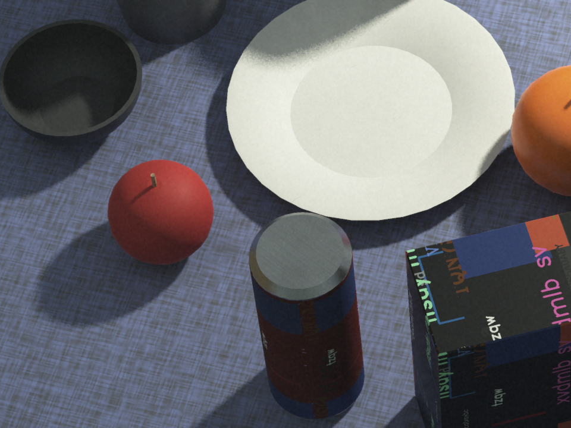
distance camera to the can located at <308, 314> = 1.31 metres
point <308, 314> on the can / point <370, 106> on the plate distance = 0.24 metres
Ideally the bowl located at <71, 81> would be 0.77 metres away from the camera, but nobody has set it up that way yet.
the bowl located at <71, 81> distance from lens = 1.54 metres
